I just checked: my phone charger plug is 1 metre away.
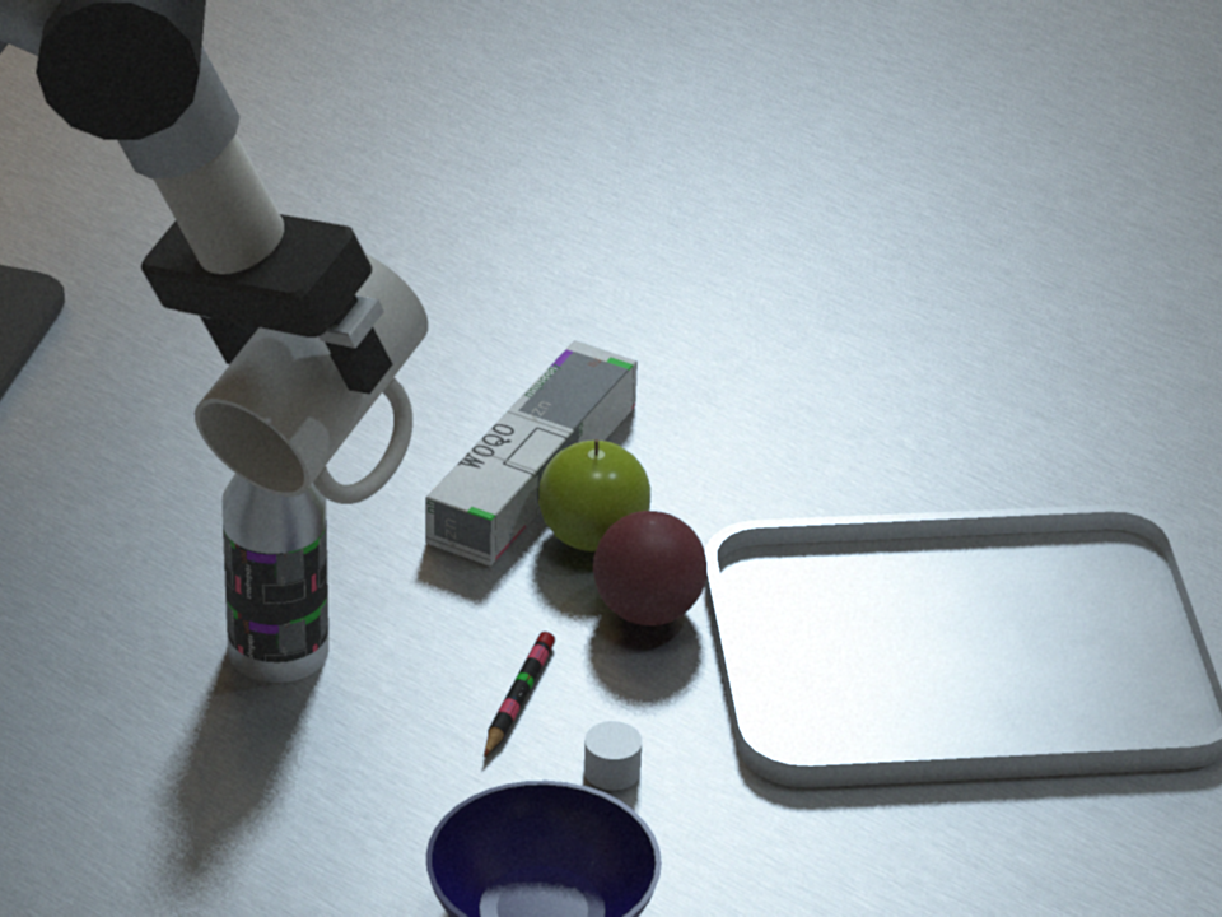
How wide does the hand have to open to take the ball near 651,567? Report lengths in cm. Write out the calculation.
Depth ≈ 229.1 cm
Edge pixels: (593, 568), (707, 568)
Span in the image = 707 − 593 = 114 px
Focal length ≈ 3970 px
True span = depth × span in the image ÷ focal length = 229.1 × 114 ÷ 3970 = 6.6 cm
